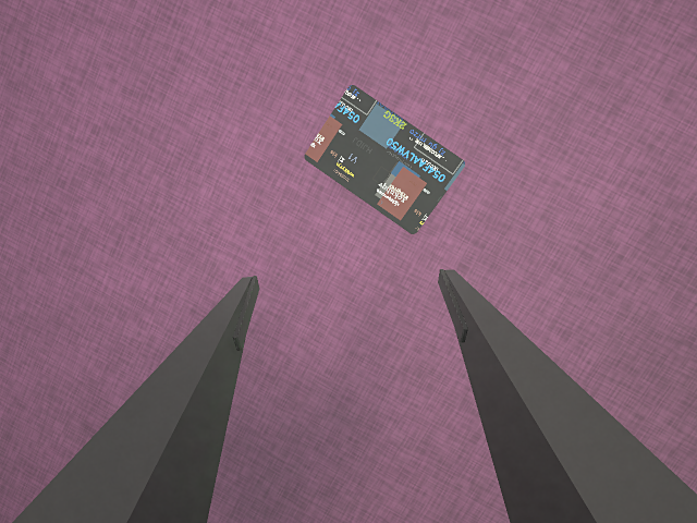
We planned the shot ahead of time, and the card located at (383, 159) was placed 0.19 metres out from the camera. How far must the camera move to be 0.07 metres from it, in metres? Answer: 0.12 metres
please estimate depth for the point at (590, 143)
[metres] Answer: 0.18 metres
